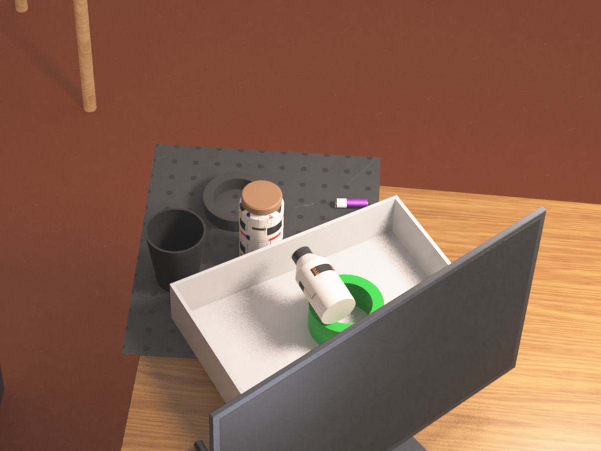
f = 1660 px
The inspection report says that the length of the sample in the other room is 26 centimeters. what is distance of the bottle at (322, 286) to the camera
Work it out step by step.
Real size ≈ 12.1 cm
Endpoints: (298, 248), (343, 318)
Size in the image = √((343 - 298)² + (318 - 248)²) = 83 px
Distance = focal length × real size / size in the image = 1660 × 12.1 / 83 = 242.0 cm
